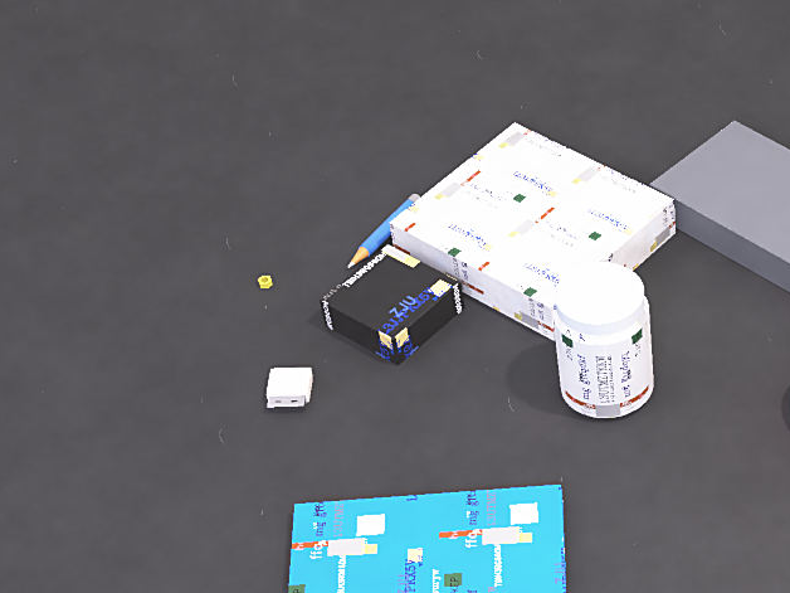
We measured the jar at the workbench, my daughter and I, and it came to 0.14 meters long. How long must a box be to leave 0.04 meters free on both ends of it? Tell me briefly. That comes to 0.22 meters.
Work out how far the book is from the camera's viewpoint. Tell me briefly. The book is at a depth of 1.8 meters.
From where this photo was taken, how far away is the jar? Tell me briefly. Measured from the camera, the jar is 1.85 meters away.
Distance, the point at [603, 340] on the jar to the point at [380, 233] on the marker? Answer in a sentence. Measured in 3D, the distance from the point at [603, 340] on the jar to the point at [380, 233] on the marker is 0.36 meters.
